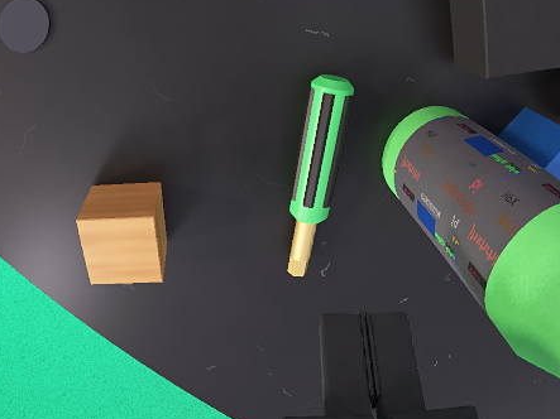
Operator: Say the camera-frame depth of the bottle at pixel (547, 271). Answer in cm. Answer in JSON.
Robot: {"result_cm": 10.6}
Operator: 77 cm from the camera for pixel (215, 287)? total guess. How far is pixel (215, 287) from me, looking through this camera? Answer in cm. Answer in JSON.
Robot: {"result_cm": 23.3}
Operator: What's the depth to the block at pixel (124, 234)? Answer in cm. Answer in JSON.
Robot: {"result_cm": 17.4}
